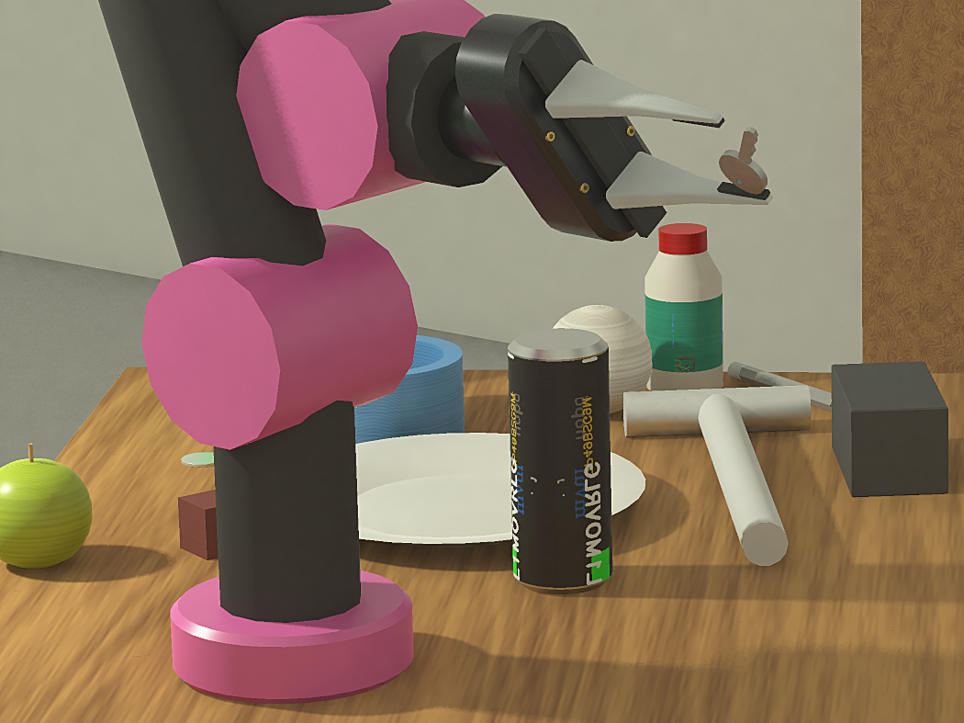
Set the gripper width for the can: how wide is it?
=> Roughly 0.05 m.
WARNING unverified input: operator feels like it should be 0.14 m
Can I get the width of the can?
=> 0.05 m wide.
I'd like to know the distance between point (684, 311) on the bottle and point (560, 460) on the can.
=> I get 0.4 m.
